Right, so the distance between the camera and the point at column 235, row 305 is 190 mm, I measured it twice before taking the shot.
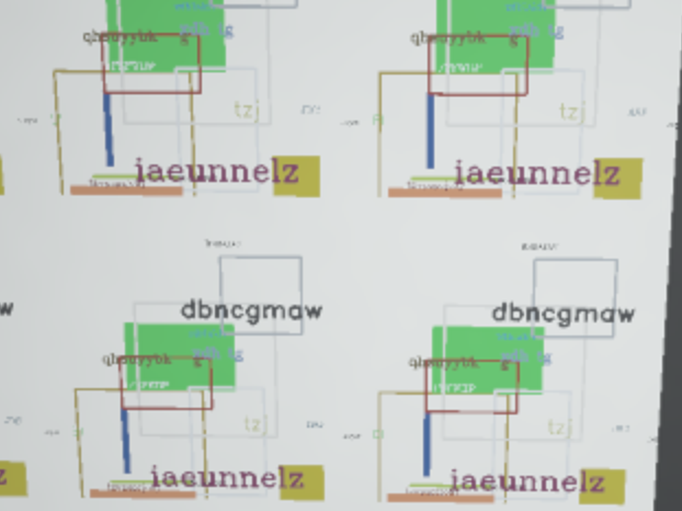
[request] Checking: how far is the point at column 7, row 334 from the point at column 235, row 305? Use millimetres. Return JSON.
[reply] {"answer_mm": 67}
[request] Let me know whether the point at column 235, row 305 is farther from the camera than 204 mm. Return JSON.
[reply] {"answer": false}
